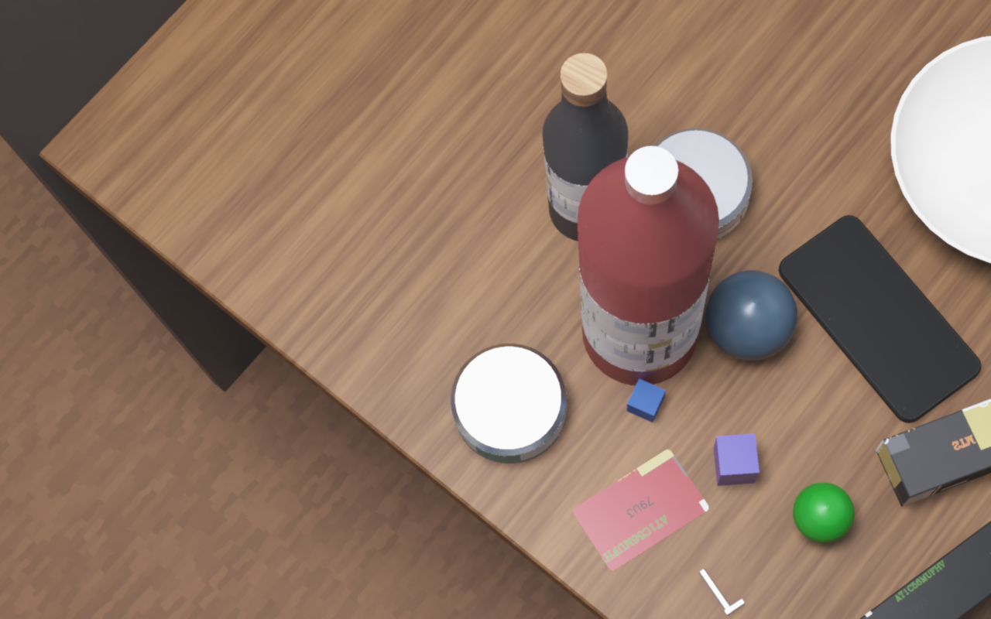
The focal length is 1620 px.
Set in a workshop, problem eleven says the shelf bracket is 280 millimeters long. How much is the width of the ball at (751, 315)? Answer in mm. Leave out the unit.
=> 65
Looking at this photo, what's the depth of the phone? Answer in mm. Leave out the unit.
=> 1213
